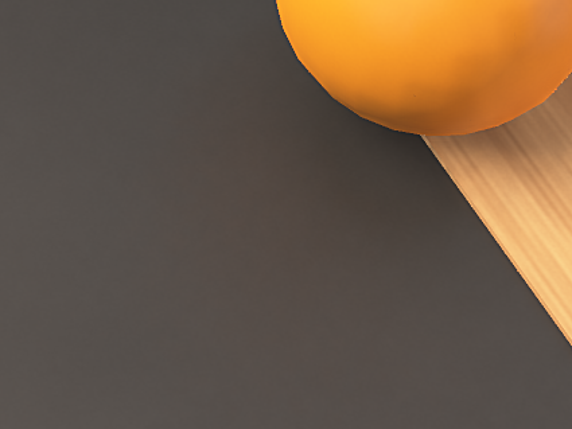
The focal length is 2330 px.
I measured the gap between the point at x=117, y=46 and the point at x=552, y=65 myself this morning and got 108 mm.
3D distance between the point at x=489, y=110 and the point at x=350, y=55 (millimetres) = 34
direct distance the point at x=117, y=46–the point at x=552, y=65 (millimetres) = 108
